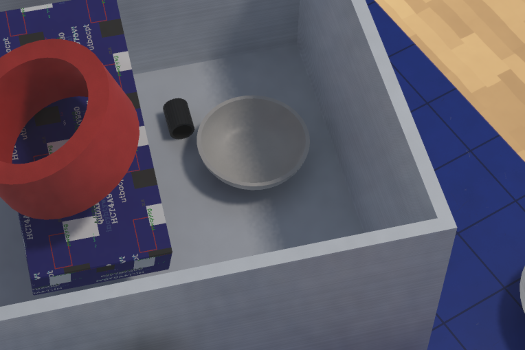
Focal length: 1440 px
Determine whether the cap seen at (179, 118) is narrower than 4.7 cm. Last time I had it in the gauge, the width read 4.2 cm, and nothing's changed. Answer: yep
